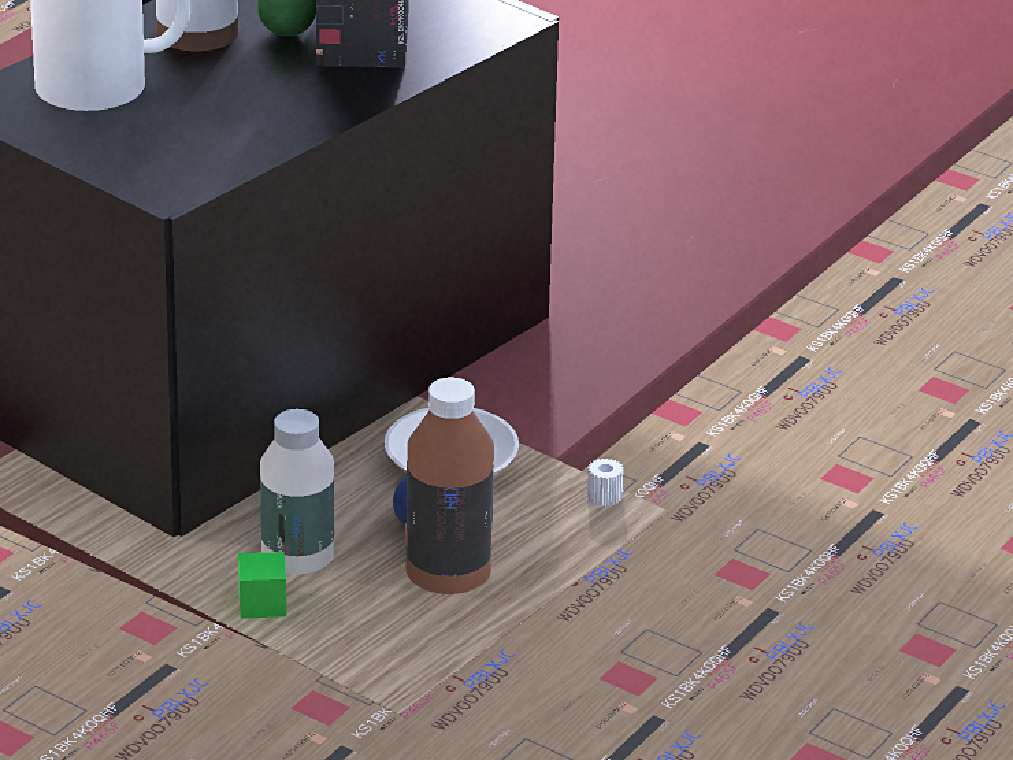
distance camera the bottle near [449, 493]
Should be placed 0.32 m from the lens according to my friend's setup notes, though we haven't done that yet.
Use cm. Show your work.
True size ≈ 5.7 cm
Endpoints: (407, 486), (492, 486)
Size in pixels = 492 - 407 = 85 px
Focal length ≈ 3550 px
Depth = focal length × true size / size in pixels = 3550 × 5.7 / 85 = 238.1 cm
